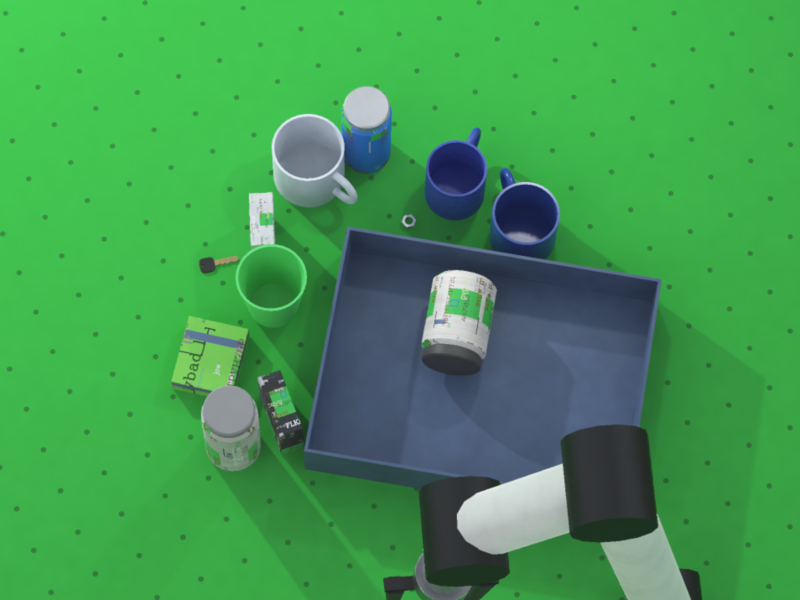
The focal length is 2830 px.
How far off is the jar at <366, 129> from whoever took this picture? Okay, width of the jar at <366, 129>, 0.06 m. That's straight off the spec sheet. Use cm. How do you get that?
Actual size = 6.0 cm (from the question)
Endpoints: (342, 129), (391, 129)
Size in the image = 391 − 342 = 49 px
Depth = focal length × actual size ÷ size in the image = 2830 × 6.0 ÷ 49 = 346.5 cm
